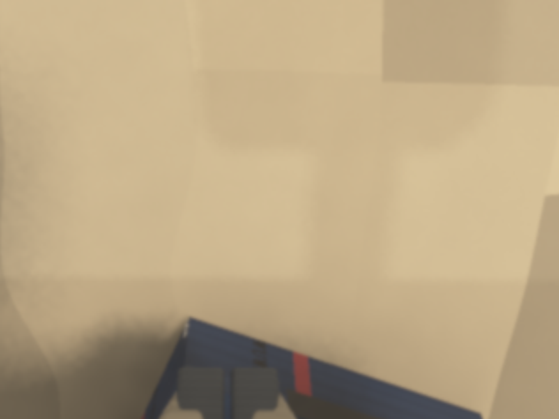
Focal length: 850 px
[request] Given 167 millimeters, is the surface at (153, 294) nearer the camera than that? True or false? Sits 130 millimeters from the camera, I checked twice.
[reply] true
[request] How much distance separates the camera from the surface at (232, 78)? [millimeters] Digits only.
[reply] 113
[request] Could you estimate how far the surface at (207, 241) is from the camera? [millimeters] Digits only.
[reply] 126
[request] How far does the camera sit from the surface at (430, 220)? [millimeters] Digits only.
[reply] 125
